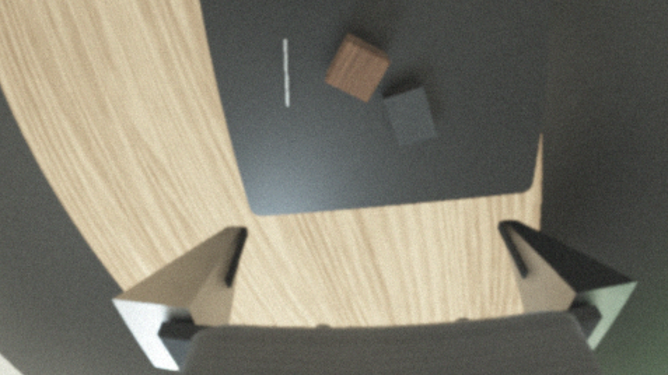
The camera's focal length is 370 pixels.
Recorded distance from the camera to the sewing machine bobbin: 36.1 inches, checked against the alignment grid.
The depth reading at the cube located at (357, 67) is 13.3 inches.
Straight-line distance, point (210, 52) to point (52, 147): 12.5 inches.
